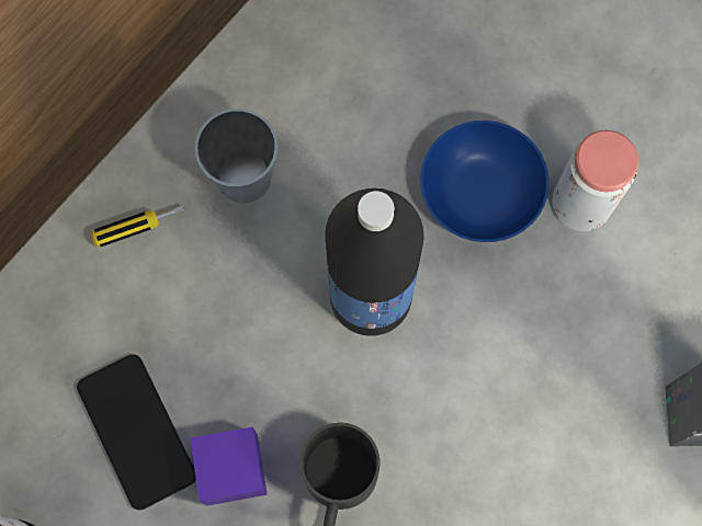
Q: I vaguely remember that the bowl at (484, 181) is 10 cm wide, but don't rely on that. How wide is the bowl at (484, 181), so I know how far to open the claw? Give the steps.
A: Depth ≈ 131.3 cm
Opposite edges: (420, 181), (548, 181)
Size in the image = 548 - 420 = 128 px
Focal length ≈ 1230 px
True size = depth * size in the image / focal length = 131.3 * 128 / 1230 = 13.7 cm
